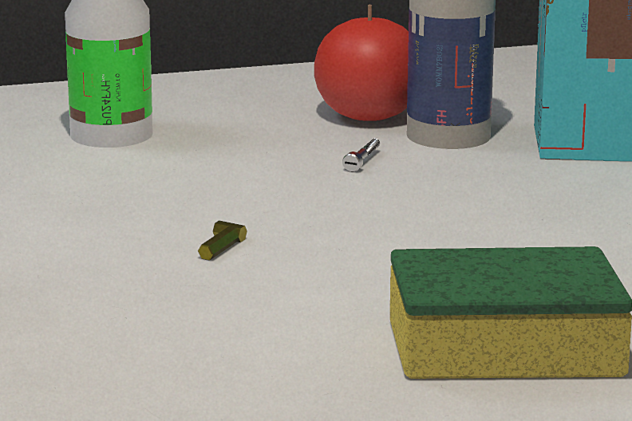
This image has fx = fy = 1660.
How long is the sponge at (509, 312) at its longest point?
10.5 cm
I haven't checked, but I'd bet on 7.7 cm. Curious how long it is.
10.5 cm
